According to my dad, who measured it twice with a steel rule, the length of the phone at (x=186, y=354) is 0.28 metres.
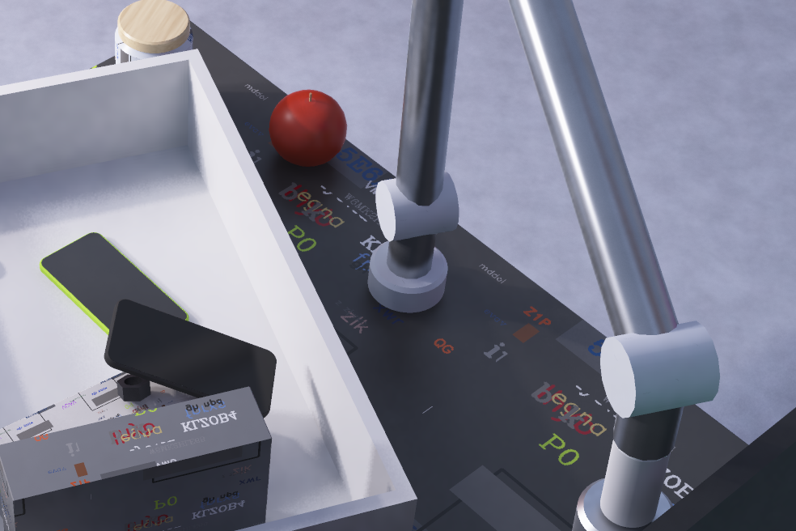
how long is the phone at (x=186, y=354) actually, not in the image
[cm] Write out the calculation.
Real size: about 28.0 cm, as given
Answer: 28.0 cm
